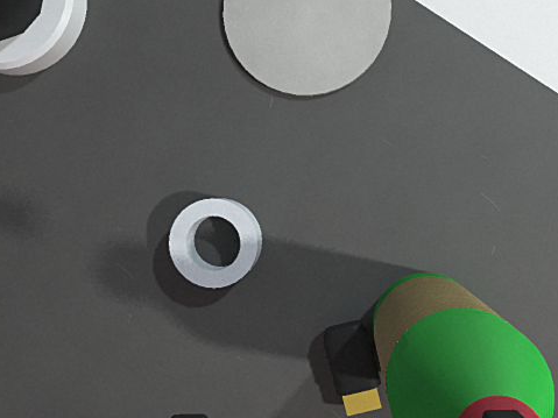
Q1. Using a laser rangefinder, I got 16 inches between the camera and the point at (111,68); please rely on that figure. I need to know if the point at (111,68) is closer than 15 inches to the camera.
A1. Nope.

